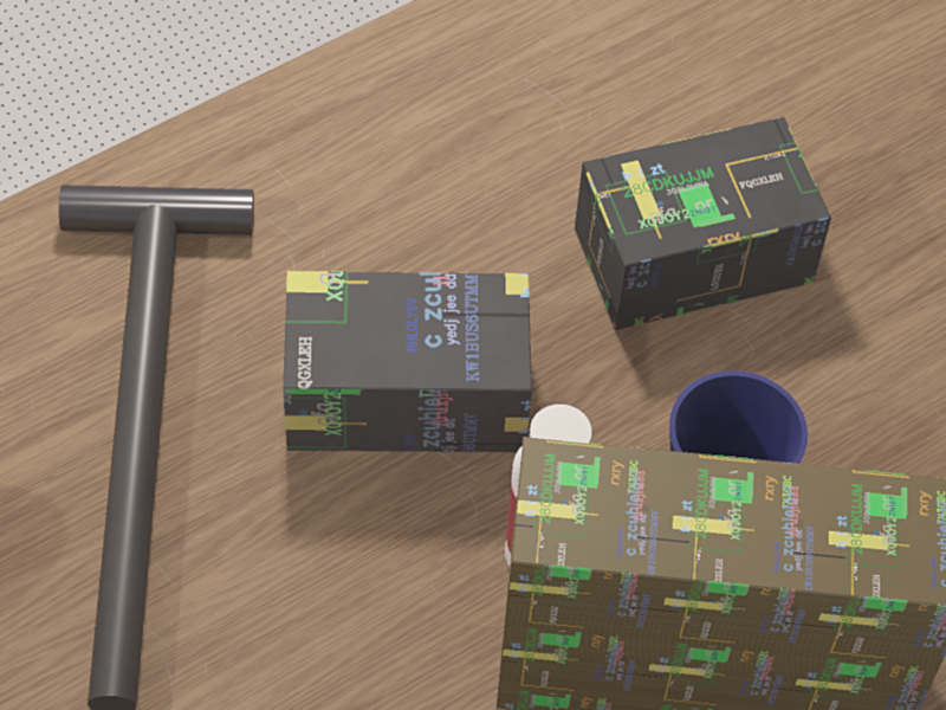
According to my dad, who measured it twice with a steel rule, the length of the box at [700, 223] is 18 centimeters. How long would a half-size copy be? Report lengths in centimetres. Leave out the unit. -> 9
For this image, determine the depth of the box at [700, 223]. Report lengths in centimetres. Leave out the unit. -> 169
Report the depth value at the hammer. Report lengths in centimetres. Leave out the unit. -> 166
